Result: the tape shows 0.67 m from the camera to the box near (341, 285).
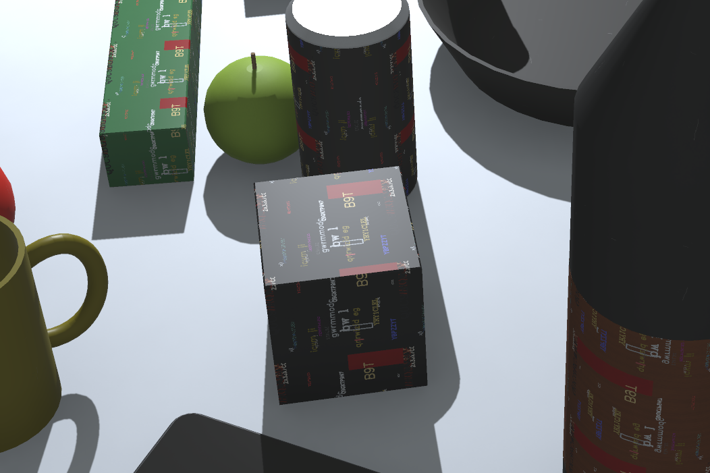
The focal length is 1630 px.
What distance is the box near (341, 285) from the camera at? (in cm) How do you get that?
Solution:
Distance from the camera: about 67.0 cm (your figure)
There's nothing to calculate: the depth is 67.0 cm.
